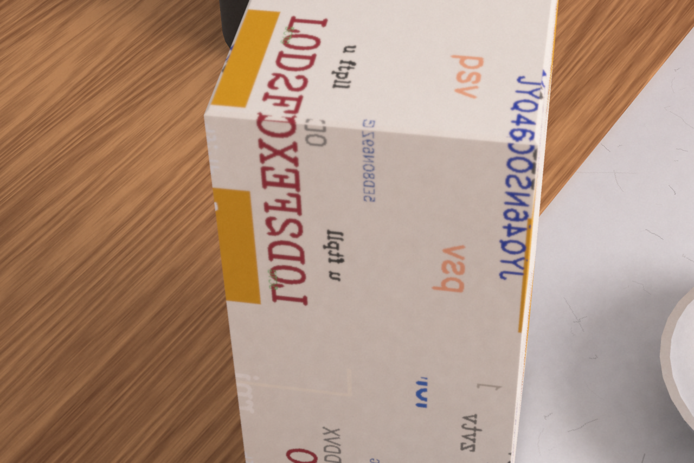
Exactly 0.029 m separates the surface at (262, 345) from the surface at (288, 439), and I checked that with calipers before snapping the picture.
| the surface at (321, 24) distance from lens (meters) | 0.255 |
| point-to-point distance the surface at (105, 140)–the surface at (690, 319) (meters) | 0.2 |
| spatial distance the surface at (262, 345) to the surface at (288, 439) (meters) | 0.029 |
